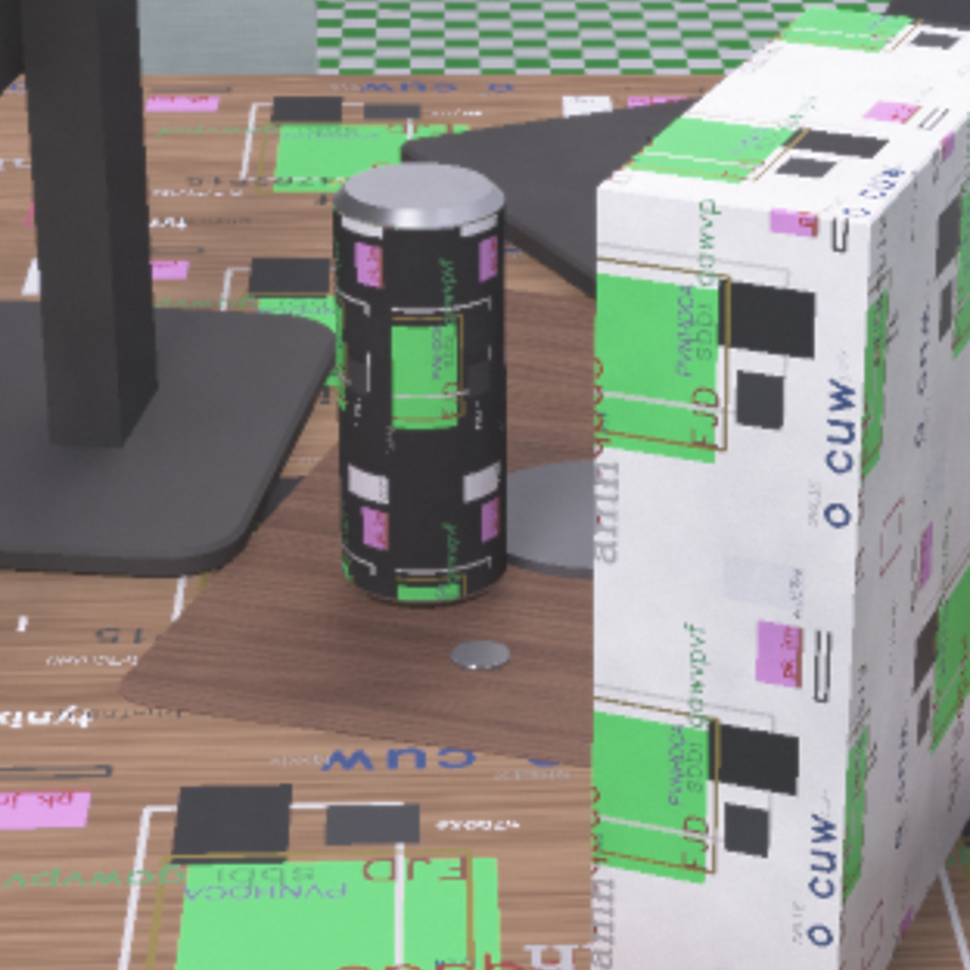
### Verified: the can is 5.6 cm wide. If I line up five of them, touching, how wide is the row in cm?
28

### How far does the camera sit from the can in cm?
111.2

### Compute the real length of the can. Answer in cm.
15.1

